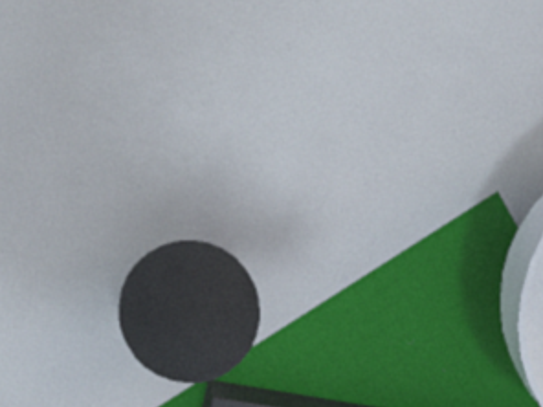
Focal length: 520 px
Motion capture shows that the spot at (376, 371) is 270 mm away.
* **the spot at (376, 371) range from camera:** 270 mm
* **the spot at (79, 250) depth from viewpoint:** 224 mm
